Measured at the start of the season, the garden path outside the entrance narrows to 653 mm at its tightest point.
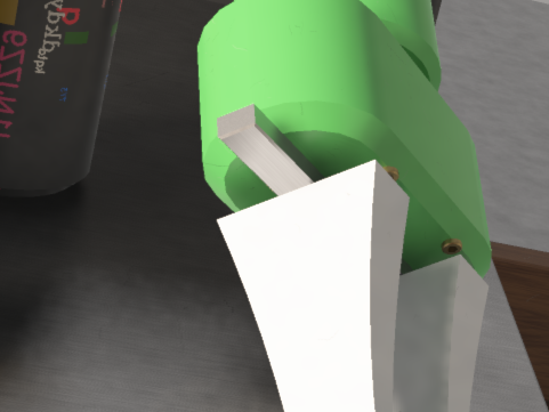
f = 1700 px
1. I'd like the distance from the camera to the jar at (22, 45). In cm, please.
67.6 centimetres.
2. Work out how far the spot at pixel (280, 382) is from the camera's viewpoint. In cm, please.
Maybe 35.5 centimetres.
